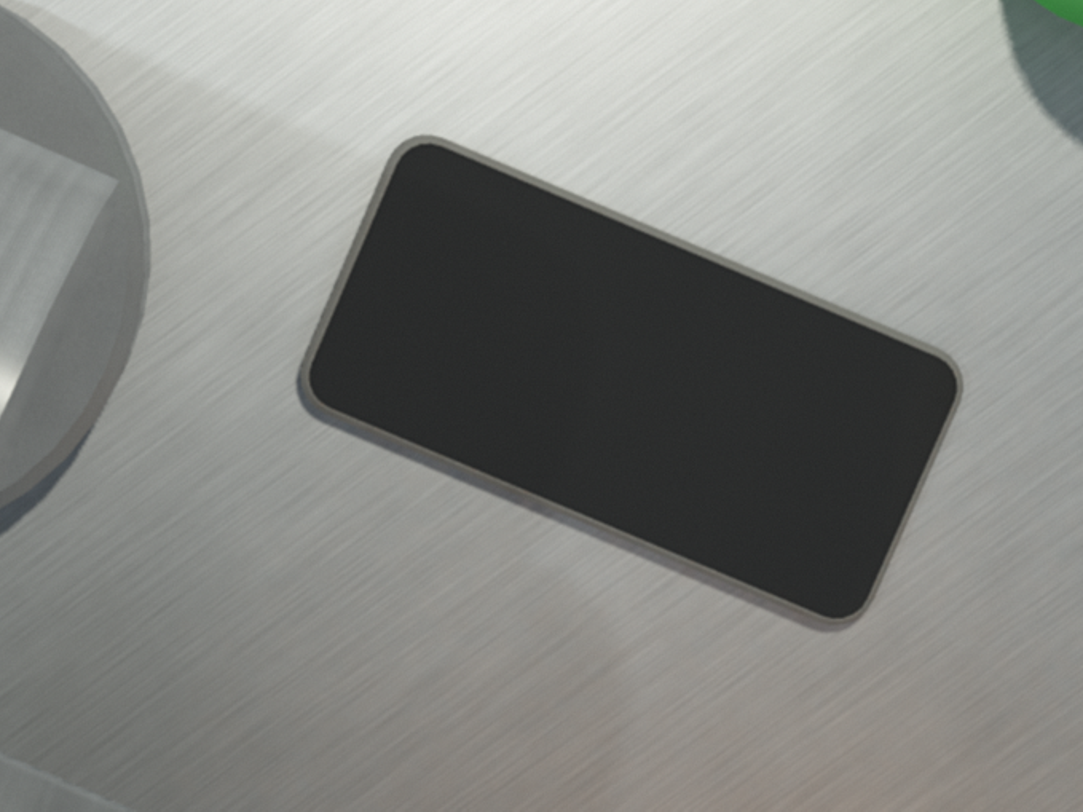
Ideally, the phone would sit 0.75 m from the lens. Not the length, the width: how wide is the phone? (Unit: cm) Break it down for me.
Distance ≈ 57.6 cm
Edge pixels: (573, 517), (689, 242)
Apparent size = √((689 − 573)² + (517 − 242)²) = 298 px
Focal length ≈ 2260 px
Real size = distance × apparent size / focal length = 57.6 × 298 / 2260 = 7.6 cm
